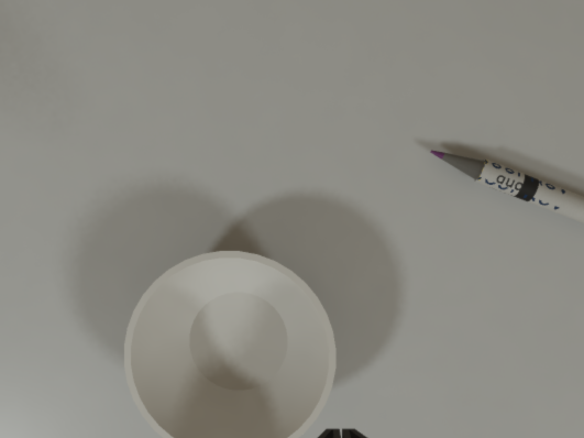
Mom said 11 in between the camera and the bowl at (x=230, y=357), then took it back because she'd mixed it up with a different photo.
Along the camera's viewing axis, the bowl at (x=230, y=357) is 10.4 in out.
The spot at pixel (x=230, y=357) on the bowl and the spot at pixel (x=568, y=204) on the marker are 6.9 in apart.
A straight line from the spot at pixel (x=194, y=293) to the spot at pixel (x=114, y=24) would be 5.4 in long.
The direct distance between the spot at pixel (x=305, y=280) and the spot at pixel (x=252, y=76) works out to 4.1 in.
